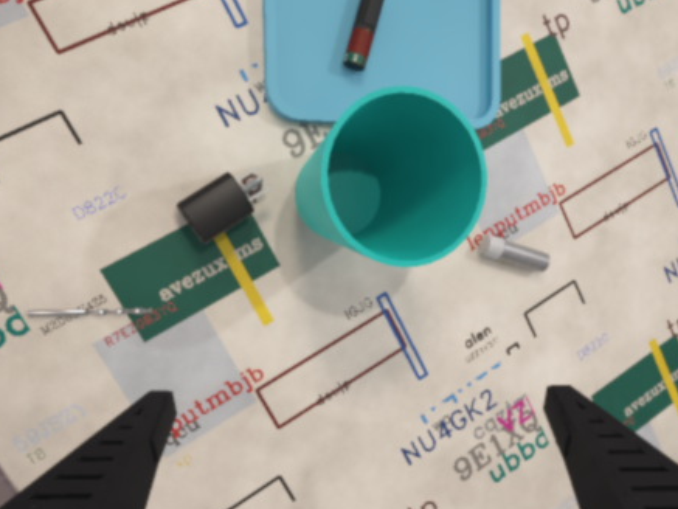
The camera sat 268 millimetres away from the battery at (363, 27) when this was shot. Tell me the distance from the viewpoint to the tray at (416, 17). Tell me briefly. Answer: The camera is 286 millimetres from the tray at (416, 17).
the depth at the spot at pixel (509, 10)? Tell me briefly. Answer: Depth: 302 millimetres.
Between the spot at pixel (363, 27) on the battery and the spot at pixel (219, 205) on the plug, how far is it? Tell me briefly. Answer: I get 102 millimetres.
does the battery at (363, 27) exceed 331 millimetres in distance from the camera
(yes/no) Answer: no
